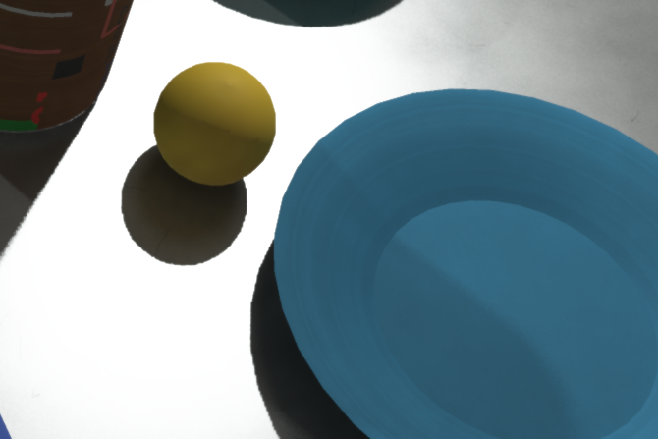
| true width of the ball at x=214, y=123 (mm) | 39 |
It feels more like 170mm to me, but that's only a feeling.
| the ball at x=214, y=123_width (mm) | 39 |
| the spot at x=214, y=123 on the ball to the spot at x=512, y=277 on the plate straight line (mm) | 112 |
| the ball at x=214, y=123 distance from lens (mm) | 769 |
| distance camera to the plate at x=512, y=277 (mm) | 793 |
